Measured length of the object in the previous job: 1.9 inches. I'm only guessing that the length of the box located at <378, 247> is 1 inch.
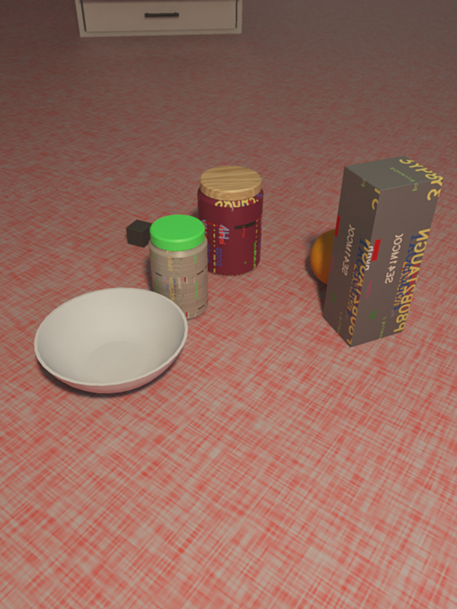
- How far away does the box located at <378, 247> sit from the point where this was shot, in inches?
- 21.6 inches
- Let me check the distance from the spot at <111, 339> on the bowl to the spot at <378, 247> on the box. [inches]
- 12.4 inches
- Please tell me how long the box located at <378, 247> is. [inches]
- 8.2 inches
